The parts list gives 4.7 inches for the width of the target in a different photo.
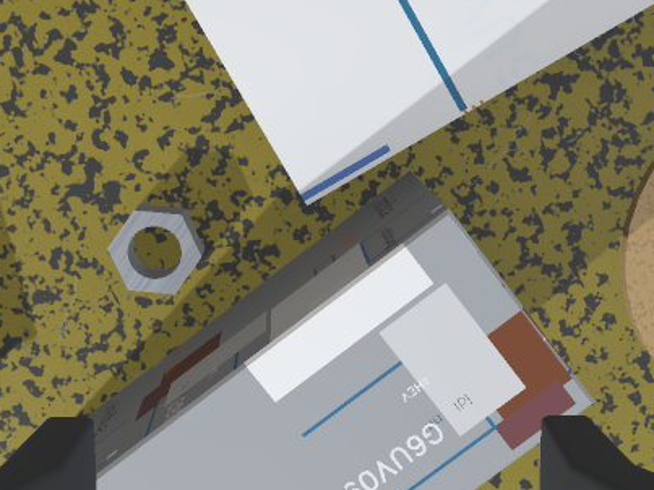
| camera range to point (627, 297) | 10.4 inches |
